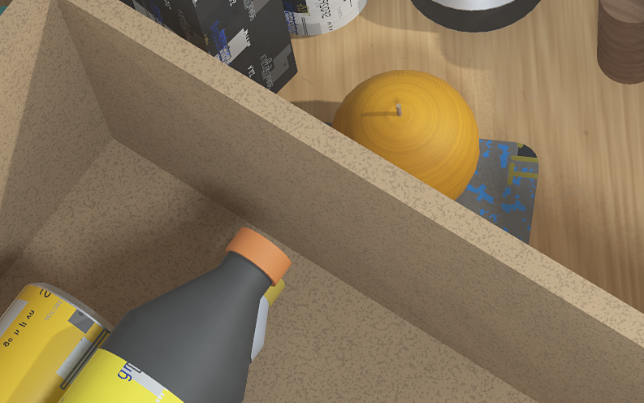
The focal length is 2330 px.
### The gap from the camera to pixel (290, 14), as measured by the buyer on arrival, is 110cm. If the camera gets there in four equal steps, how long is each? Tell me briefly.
That would be 27.5cm.

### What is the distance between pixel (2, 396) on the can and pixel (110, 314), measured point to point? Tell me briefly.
Measured point to point, pixel (2, 396) on the can and pixel (110, 314) are 12cm apart.

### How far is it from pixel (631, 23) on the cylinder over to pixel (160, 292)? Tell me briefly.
Taking depth into account, pixel (631, 23) on the cylinder and pixel (160, 292) are 24.7cm apart.

